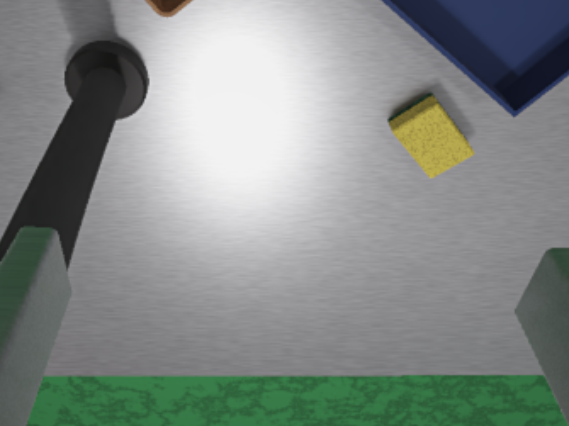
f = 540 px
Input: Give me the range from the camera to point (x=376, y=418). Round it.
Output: 97 inches.
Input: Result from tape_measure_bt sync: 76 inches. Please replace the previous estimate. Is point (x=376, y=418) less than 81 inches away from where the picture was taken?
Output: Yes.
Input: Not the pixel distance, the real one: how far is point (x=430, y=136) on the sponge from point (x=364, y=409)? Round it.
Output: 62 inches.
